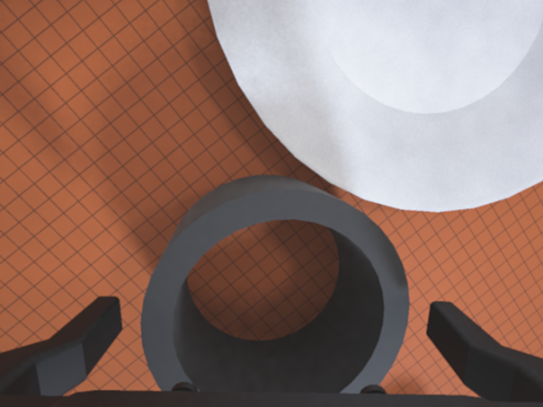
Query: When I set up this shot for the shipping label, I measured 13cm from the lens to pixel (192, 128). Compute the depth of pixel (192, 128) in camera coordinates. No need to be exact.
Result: 13cm
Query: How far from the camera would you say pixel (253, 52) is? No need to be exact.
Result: 11cm
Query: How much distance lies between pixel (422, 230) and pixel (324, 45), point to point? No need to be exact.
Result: 9cm
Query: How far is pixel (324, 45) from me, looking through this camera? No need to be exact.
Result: 13cm
